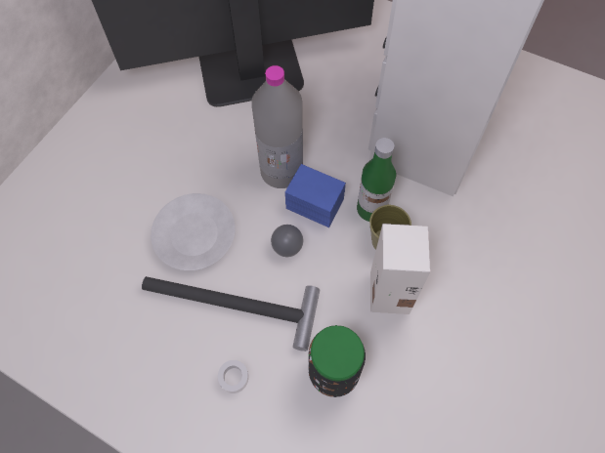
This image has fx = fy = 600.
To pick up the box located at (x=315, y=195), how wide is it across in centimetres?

~10.3 centimetres

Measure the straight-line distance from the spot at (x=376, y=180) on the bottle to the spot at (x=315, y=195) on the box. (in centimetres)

~13.5 centimetres

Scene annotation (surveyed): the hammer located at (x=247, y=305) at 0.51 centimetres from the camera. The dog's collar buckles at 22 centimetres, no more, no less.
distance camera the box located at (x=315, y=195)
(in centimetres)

~112.3 centimetres

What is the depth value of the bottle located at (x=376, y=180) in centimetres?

~104.2 centimetres

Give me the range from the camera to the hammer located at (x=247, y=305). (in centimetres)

It looks closer to 106.6 centimetres, so I'd double-check that 0.51 centimetres.

